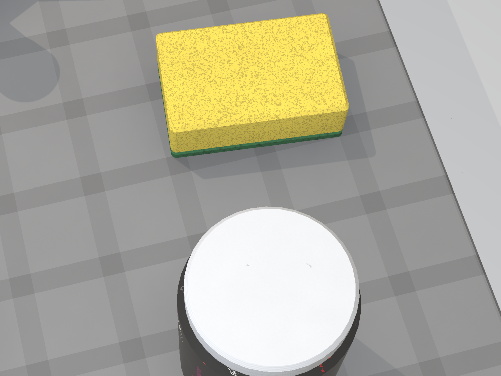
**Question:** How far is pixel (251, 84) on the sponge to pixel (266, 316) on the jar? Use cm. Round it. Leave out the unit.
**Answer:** 18

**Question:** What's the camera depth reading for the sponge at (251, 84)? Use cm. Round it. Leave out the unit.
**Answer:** 58

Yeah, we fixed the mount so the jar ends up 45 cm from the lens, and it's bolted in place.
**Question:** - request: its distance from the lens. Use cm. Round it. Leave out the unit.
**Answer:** 45

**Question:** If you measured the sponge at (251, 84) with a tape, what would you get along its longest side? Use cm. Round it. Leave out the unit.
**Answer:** 10

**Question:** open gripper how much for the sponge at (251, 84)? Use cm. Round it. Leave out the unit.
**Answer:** 7

